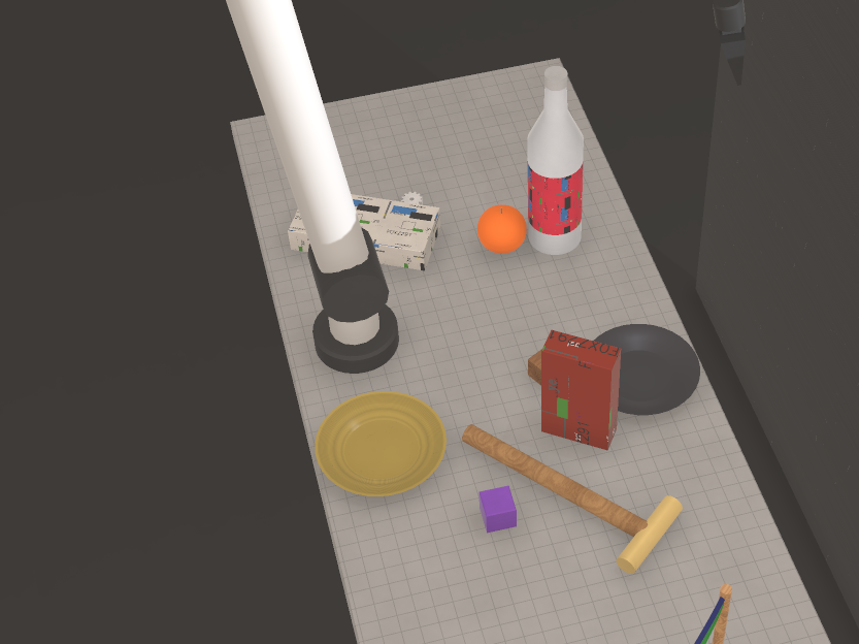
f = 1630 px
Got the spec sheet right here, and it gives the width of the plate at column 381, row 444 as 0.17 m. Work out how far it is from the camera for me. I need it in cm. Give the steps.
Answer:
Physical size = 17.0 cm (as stated)
Edges: (315, 443), (445, 443)
Size in pixels = 445 - 315 = 130 px
Depth = focal length * physical size / size in pixels = 1630 * 17.0 / 130 = 213.2 cm
